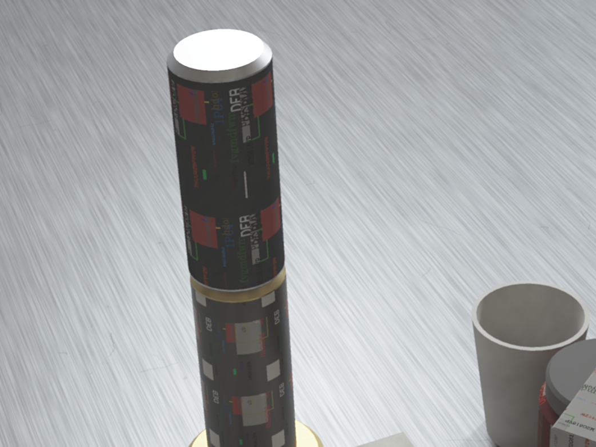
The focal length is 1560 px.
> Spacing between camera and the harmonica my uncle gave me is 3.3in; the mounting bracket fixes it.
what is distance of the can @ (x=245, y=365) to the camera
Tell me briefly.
About 33.9in.
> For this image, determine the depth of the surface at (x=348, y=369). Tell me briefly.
I'd say 41.3in.
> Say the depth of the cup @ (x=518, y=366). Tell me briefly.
About 36.3in.
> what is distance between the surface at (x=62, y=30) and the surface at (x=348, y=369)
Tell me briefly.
roughly 23.8in
